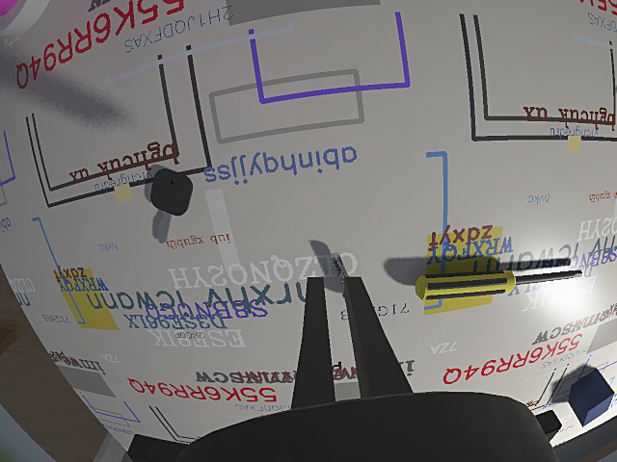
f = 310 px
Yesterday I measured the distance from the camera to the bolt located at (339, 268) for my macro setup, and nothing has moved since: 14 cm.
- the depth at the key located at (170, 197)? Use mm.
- 135 millimetres
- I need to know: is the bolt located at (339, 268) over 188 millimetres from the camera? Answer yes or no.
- no
